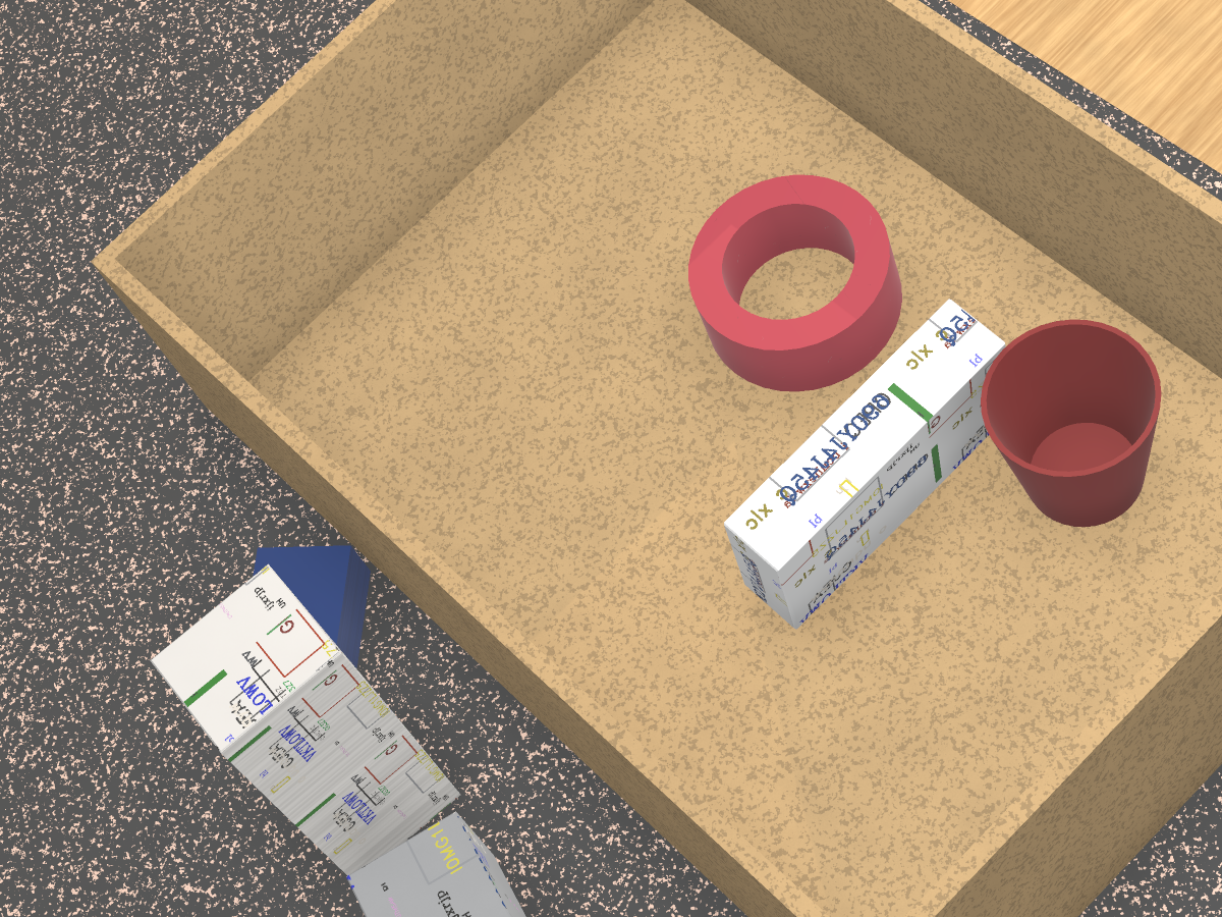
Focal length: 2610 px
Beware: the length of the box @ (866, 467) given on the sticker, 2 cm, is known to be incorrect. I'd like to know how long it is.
Approximately 19 cm.
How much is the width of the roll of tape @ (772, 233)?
My estimate is 11 cm.
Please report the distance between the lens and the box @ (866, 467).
135 cm, roughly.
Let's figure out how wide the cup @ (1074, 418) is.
roughly 9 cm
